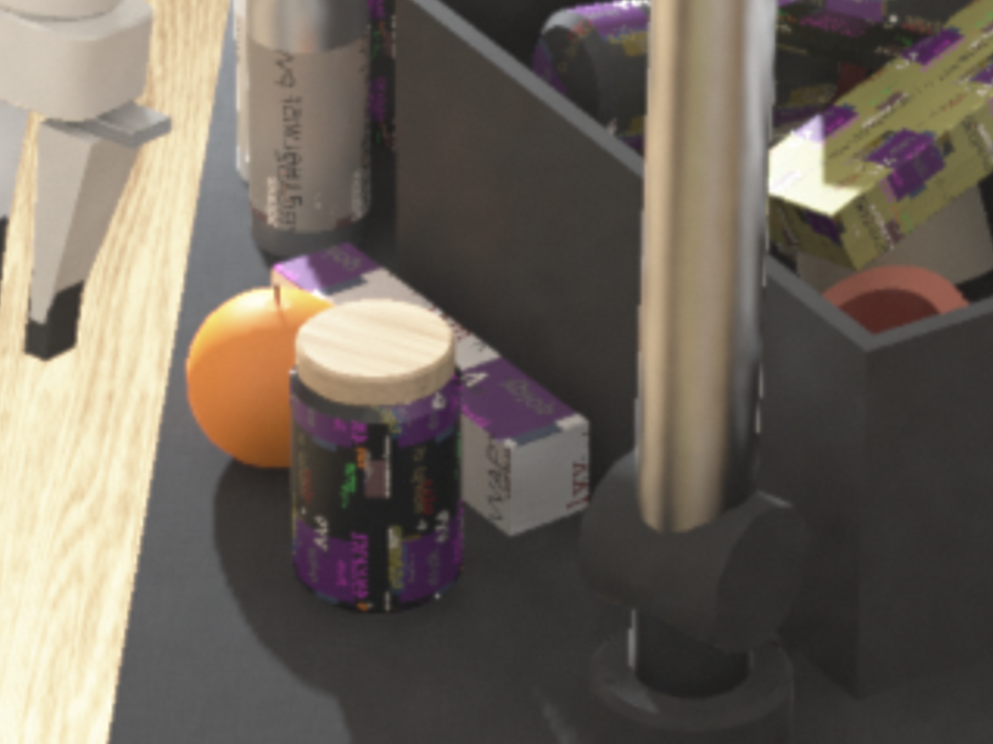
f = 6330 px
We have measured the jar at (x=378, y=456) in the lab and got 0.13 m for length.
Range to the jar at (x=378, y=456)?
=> 2.61 m
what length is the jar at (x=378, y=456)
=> 0.13 m
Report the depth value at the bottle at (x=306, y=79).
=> 2.88 m
